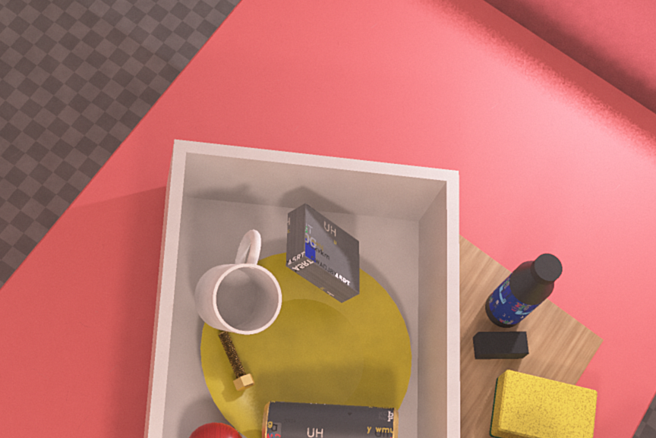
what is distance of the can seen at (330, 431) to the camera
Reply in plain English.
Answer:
Its depth is about 121 centimeters.
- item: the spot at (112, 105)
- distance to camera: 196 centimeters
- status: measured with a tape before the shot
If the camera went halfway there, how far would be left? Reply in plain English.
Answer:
Going by the figure you gave, it's 98 centimeters.
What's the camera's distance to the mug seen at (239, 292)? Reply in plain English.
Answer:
That's 119 centimeters.
